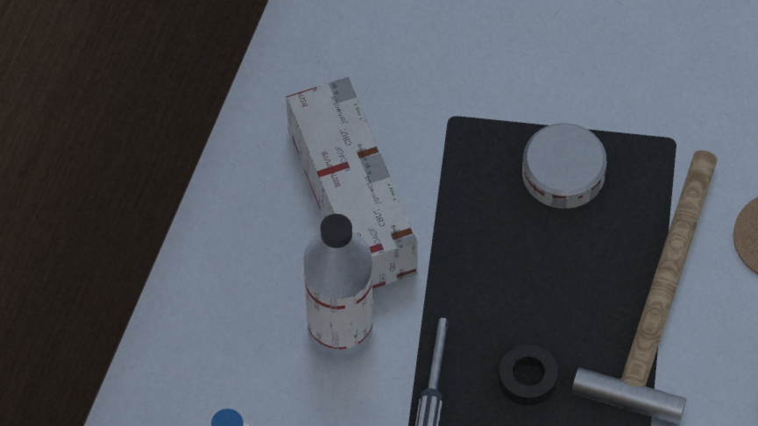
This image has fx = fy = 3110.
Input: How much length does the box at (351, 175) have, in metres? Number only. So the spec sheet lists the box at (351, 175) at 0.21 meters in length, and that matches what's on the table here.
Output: 0.21
